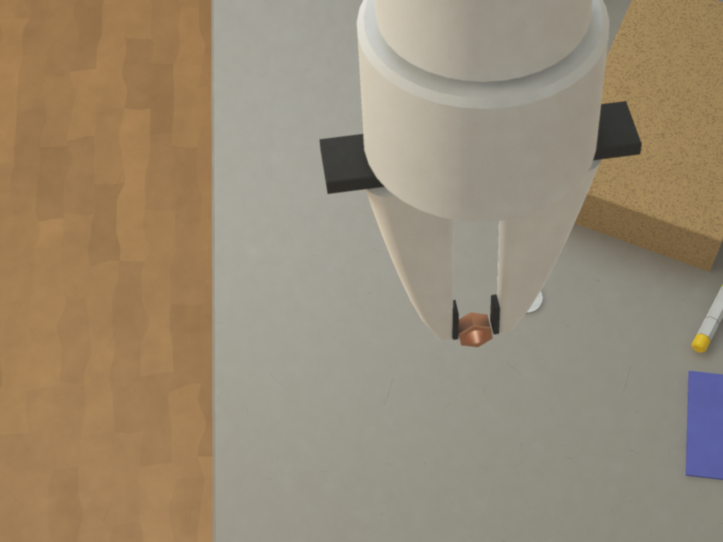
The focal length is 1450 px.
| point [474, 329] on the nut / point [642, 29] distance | 0.484m |
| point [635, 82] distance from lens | 0.964m |
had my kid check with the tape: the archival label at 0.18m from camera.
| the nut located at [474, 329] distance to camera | 0.562m |
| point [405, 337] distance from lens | 0.926m |
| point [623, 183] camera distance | 0.928m |
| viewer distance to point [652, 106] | 0.955m |
